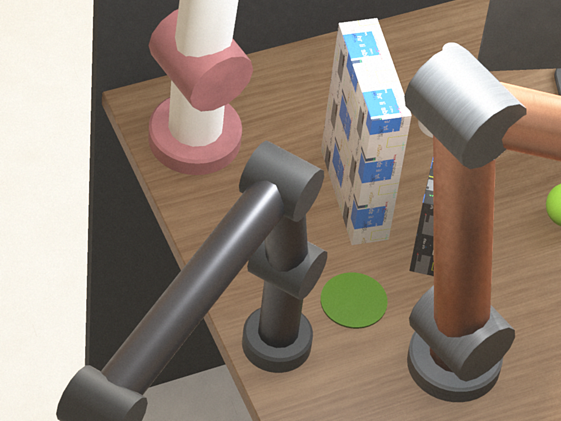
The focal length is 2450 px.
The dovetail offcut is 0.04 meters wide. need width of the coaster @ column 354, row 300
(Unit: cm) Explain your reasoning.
Depth ≈ 347.4 cm
Opposite edges: (320, 300), (387, 300)
Span in pixels = 387 - 320 = 67 px
Actual span = depth · span in pixels / focal length = 347.4 · 67 / 2450 = 9.5 cm
